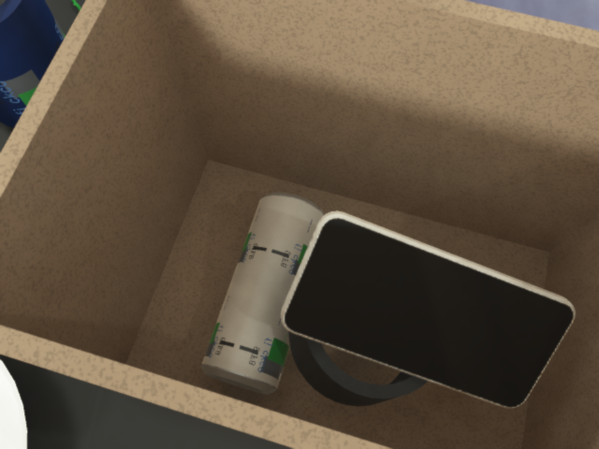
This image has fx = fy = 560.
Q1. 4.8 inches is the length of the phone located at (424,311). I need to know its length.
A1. 4.8 inches

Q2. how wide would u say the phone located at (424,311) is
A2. about 2.3 inches

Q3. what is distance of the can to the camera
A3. about 11.6 inches

